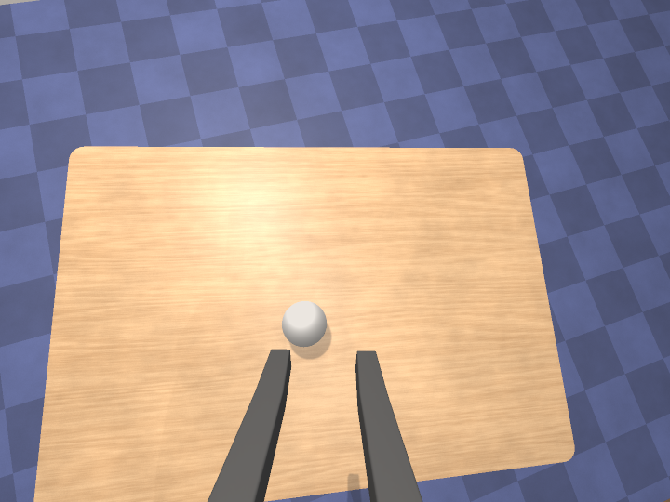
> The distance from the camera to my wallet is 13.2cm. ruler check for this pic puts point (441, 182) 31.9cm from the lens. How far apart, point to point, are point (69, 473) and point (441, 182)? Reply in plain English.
Straight line: 40.5cm.
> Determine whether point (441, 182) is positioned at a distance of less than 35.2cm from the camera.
yes
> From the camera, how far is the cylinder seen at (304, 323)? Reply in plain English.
That's 25.2cm.
